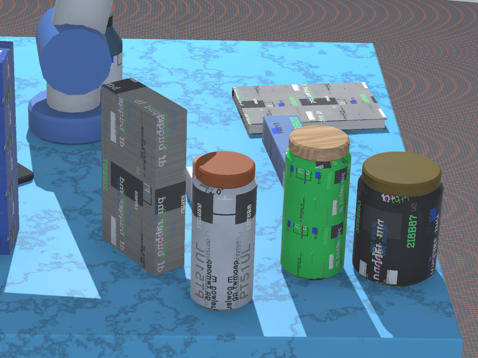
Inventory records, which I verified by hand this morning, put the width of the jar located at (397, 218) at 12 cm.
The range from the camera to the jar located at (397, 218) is 221 cm.
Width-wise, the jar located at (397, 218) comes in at 12 cm.
